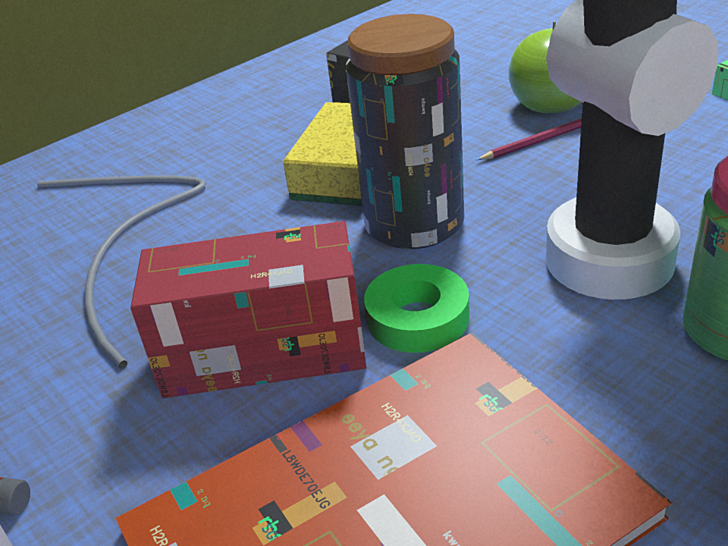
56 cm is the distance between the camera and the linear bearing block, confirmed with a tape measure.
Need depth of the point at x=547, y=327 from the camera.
Approximately 53.4 cm.
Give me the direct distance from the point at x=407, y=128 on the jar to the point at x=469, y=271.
Approximately 11.2 cm.
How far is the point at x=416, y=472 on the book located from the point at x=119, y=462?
Approximately 17.4 cm.
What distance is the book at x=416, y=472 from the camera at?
Approximately 43.6 cm.
